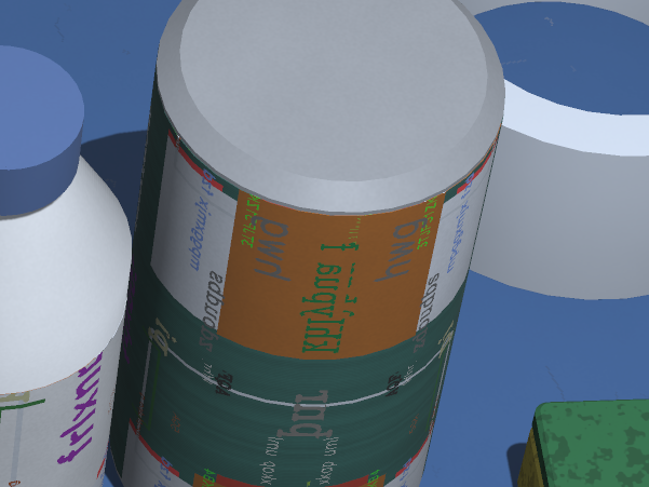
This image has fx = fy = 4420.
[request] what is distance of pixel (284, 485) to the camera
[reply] 87.3 cm.
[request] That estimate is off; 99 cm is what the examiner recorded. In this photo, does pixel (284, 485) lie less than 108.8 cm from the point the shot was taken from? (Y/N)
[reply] Y.
